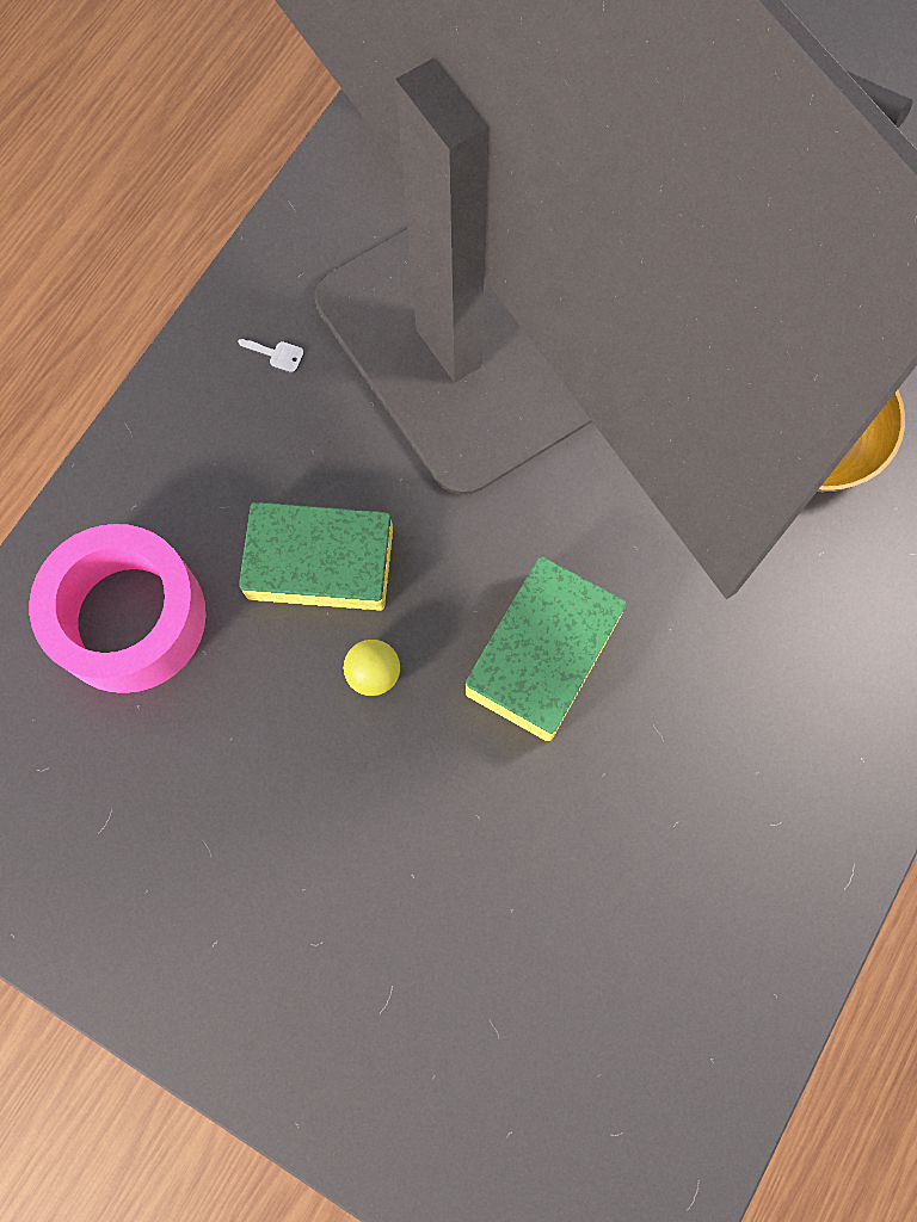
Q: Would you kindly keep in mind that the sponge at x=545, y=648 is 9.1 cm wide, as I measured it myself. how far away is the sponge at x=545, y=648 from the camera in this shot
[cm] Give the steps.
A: Physical size ≈ 9.1 cm (from the question)
Opposite edges: (499, 622), (588, 672)
Apparent size = √((588 - 499)² + (672 - 622)²) = 102 px
Focal length ≈ 1130 px
Depth = focal length × physical size / apparent size = 1130 × 9.1 / 102 = 100.8 cm
